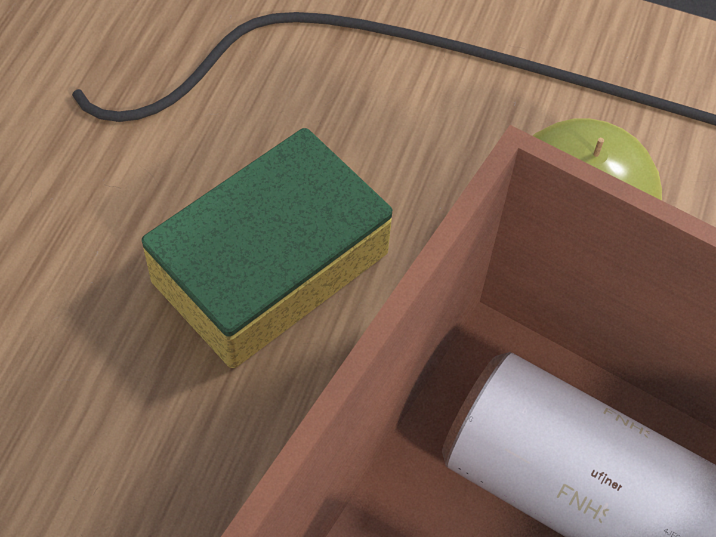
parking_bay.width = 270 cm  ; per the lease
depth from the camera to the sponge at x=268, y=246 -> 50.9 cm
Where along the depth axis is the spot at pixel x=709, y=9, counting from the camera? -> 146.6 cm
